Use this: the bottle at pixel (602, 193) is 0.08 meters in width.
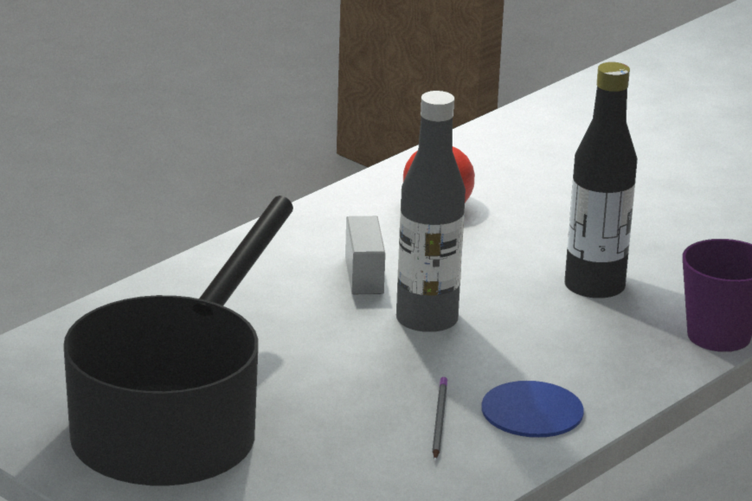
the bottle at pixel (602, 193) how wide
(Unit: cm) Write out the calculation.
Physical size = 8.0 cm (given)
Answer: 8.0 cm
